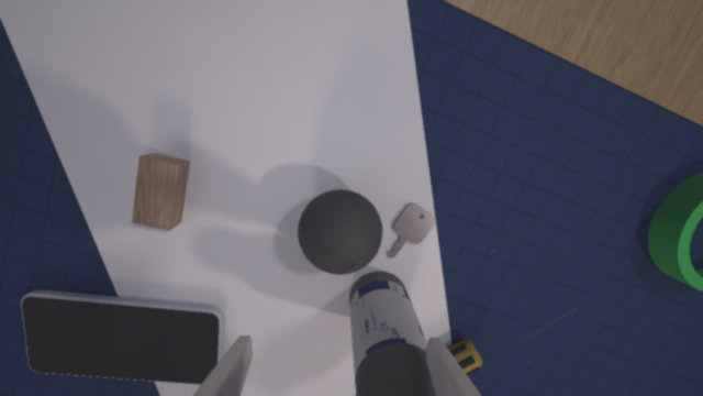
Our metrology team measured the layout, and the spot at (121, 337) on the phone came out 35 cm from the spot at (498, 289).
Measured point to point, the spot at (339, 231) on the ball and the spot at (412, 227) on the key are 9 cm apart.
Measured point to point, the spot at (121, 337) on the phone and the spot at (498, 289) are 35 cm apart.
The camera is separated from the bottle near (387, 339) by 21.2 cm.
